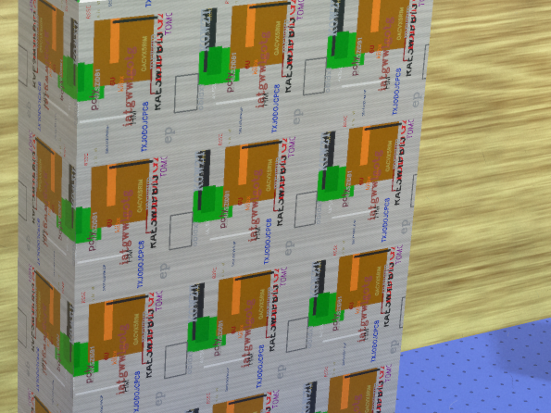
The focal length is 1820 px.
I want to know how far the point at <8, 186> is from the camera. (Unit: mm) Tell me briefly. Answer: The point at <8, 186> is at a depth of 1137 millimeters.
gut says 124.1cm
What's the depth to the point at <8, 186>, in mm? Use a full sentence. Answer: The distance from the camera to the point at <8, 186> is 1137 millimeters.
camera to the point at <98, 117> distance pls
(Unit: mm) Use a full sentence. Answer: The range from the camera to the point at <98, 117> is 697 millimeters.
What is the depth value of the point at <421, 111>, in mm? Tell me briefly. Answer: The depth of the point at <421, 111> is 777 millimeters.
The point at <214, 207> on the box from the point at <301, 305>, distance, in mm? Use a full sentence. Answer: Going straight from the point at <214, 207> on the box to the point at <301, 305> covers 69 millimeters.
